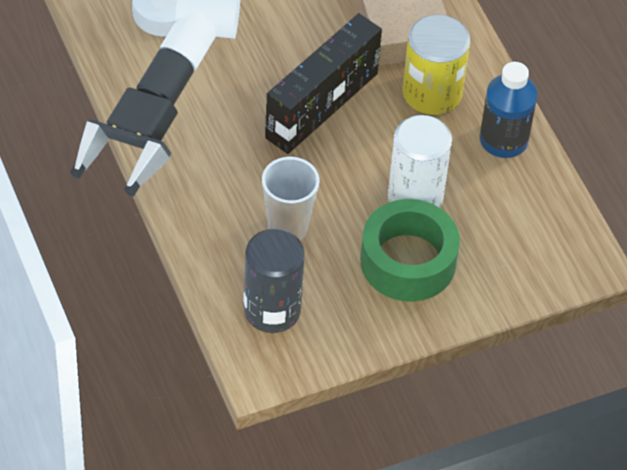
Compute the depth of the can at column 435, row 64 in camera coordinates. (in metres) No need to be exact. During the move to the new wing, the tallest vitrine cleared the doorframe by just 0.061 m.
2.9 m
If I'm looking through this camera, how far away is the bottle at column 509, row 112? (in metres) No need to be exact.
2.9 m
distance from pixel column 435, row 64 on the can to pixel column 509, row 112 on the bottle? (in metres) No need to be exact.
0.1 m
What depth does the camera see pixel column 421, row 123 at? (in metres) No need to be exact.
2.8 m
